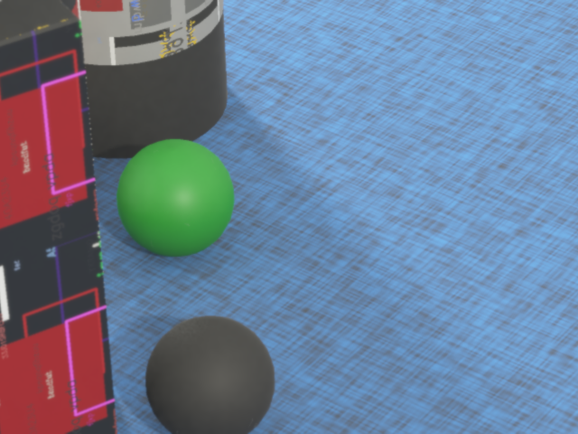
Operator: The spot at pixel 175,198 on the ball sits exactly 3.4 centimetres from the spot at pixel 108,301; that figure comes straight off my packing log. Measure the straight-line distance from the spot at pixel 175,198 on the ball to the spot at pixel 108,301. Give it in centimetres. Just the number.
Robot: 3.4
